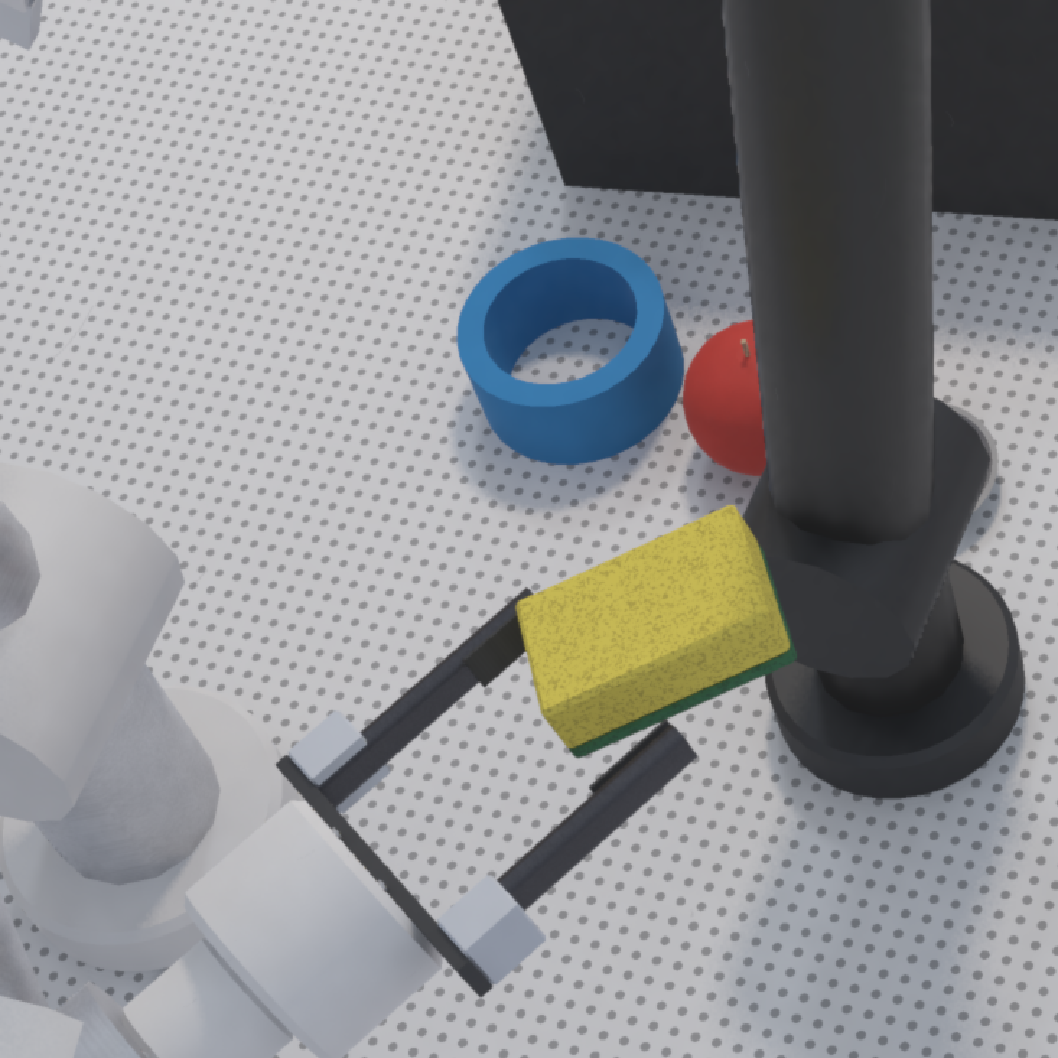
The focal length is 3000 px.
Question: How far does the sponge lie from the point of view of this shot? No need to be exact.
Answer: About 1.06 m.

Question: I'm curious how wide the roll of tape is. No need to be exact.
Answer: About 0.1 m.

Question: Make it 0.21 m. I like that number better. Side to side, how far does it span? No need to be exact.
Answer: About 0.1 m.

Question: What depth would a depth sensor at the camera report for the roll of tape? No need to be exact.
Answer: About 1.49 m.

